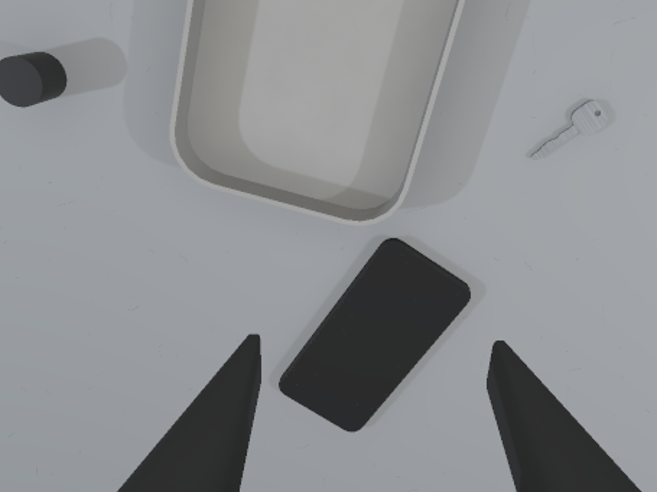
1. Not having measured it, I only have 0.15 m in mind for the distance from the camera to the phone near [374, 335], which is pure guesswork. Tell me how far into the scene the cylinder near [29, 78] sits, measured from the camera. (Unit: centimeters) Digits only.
40.6
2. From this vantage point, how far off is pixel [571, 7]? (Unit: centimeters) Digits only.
37.6
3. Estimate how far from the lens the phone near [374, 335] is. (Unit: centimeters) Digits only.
47
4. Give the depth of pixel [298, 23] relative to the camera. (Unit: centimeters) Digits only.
39.8
